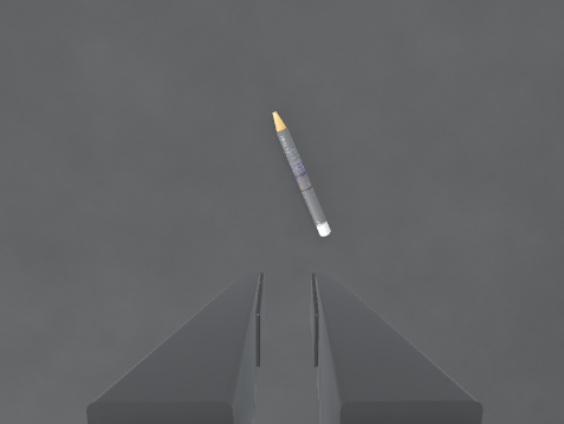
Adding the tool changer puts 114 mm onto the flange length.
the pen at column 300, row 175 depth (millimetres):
387
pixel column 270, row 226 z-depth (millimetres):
404
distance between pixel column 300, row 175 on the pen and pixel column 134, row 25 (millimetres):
131
